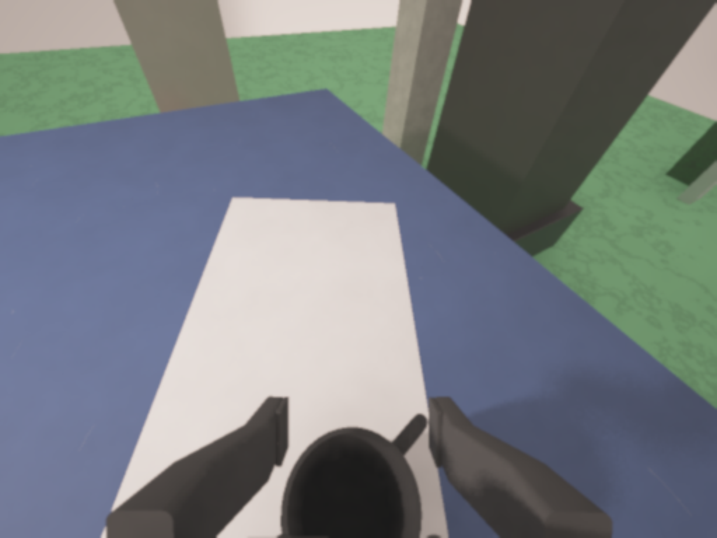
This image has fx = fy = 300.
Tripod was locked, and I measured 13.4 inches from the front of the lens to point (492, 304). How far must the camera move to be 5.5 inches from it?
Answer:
That would be 7.9 inches.
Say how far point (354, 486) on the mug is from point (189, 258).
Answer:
It comes to 11.5 inches.
